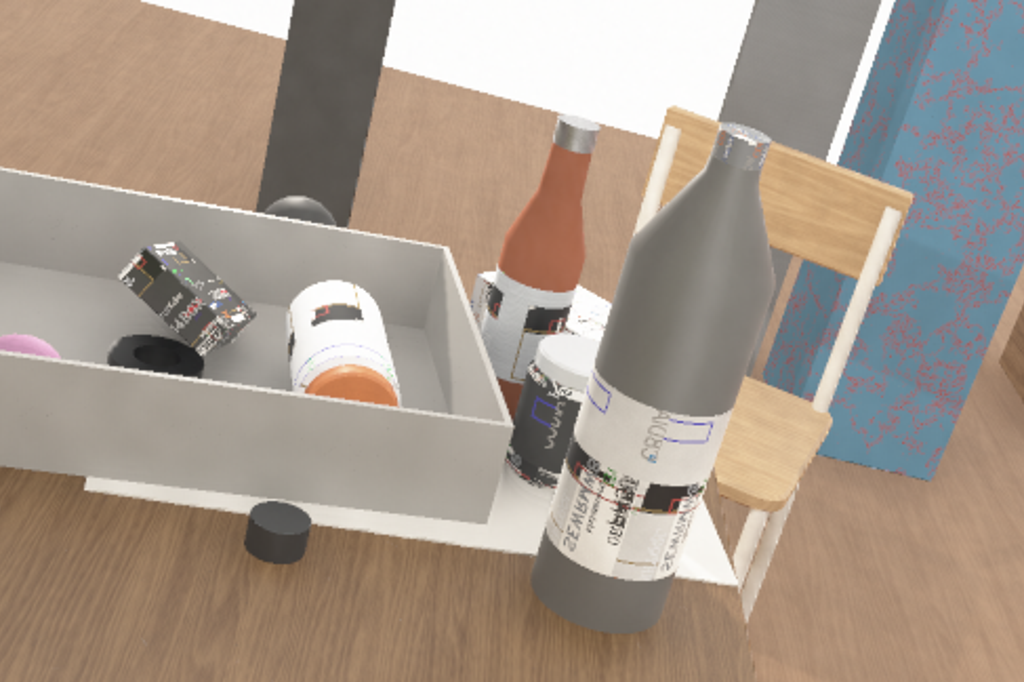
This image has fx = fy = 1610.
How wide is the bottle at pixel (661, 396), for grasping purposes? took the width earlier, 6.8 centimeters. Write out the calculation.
Real size ≈ 6.8 cm (given)
So the width is 6.8 cm.
